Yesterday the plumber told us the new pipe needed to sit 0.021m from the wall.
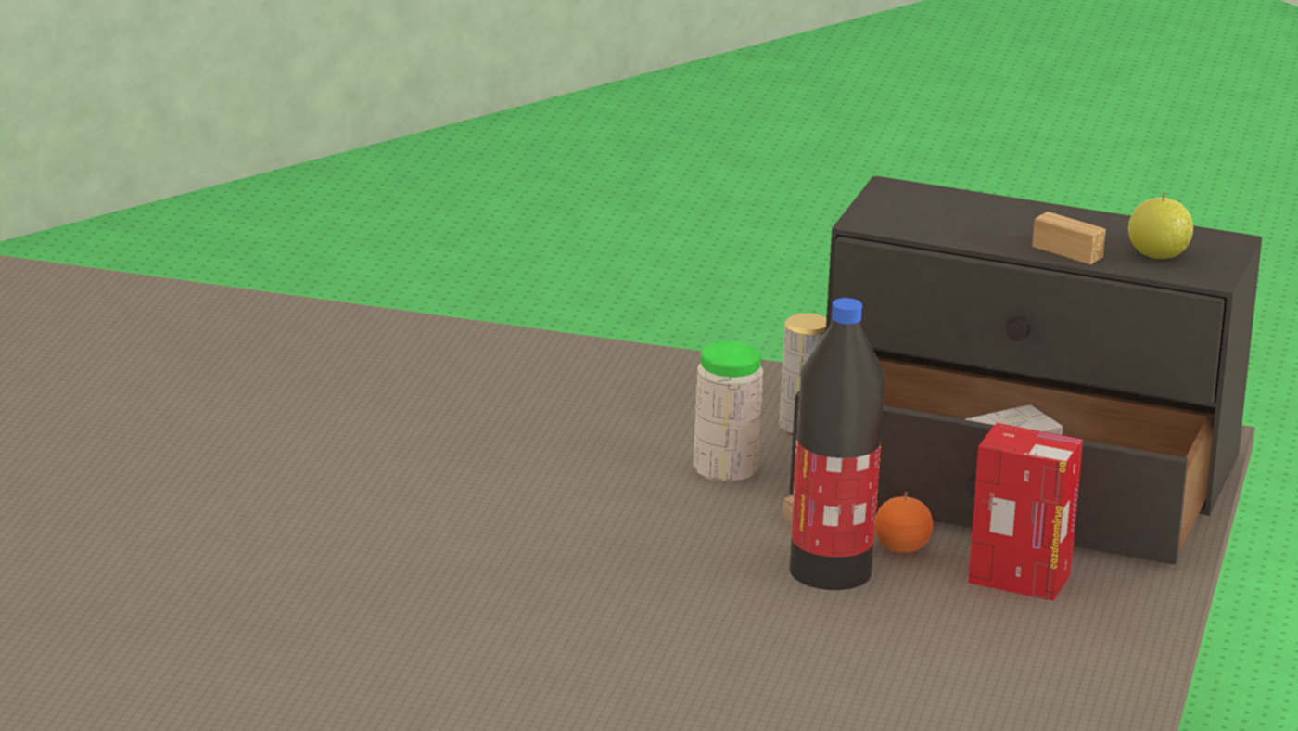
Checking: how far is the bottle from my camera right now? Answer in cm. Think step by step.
Physical size ≈ 31.9 cm
Opposite edges: (828, 589), (847, 299)
Size in pixels = √((847 - 828)² + (589 - 299)²) = 291 px
Focal length ≈ 4030 px
Depth = focal length · physical size / size in pixels = 4030 · 31.9 / 291 = 441.8 cm
